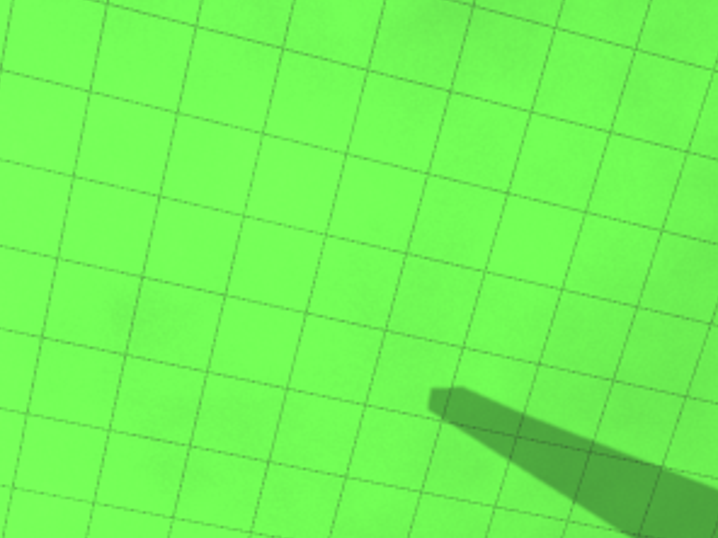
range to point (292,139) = 193 mm
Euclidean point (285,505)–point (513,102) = 101 mm
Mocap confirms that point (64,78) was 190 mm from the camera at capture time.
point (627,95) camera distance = 200 mm
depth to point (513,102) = 198 mm
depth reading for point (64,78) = 190 mm
